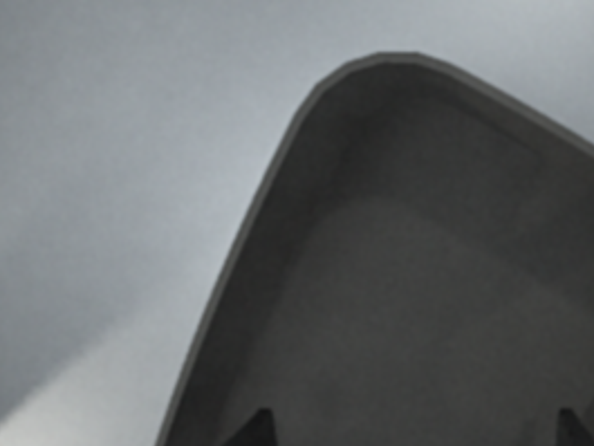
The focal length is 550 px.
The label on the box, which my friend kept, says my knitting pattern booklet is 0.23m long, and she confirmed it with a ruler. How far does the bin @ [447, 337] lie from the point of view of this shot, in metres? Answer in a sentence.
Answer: The range from the camera to the bin @ [447, 337] is 0.147m.
